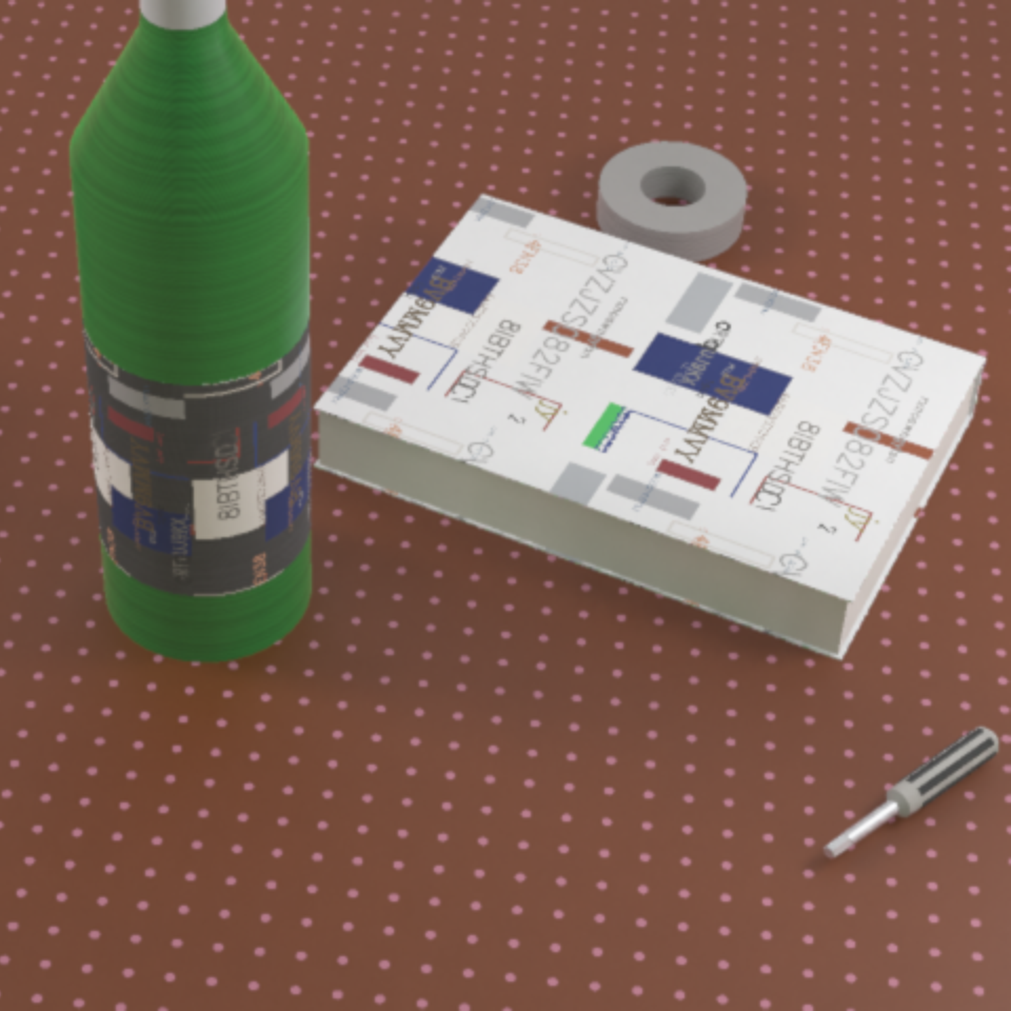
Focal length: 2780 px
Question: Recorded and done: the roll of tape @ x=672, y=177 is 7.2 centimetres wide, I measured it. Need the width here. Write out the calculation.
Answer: Physical size ≈ 7.2 cm (from the question)
There's nothing to calculate: the width is 7.2 cm.
